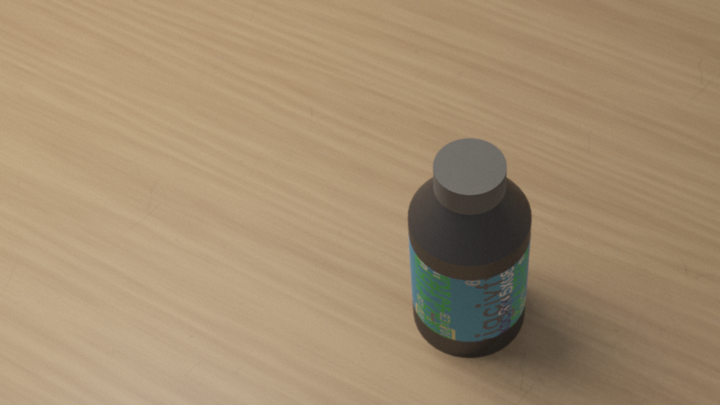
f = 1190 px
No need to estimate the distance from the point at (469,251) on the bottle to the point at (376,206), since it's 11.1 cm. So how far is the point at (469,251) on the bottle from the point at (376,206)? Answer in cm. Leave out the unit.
11.1
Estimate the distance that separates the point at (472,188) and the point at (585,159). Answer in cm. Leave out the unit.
14.2
